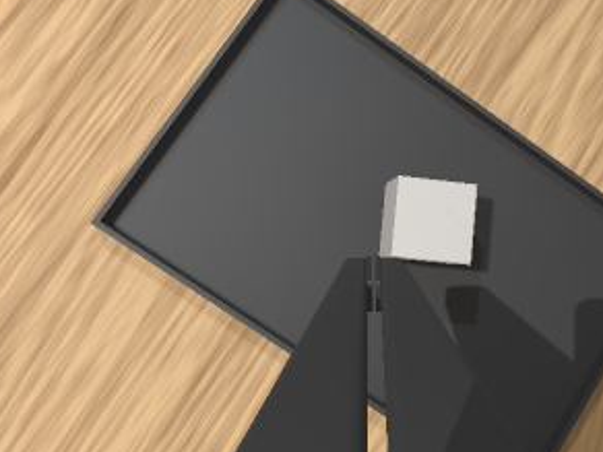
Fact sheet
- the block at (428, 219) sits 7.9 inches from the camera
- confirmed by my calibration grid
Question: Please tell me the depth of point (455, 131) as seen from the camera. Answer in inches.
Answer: The depth is 9 inches.

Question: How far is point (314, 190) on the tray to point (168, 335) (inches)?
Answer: It comes to 2.6 inches.

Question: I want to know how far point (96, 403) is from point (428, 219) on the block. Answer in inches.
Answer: I get 4.7 inches.

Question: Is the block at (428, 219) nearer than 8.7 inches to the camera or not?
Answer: Yep.

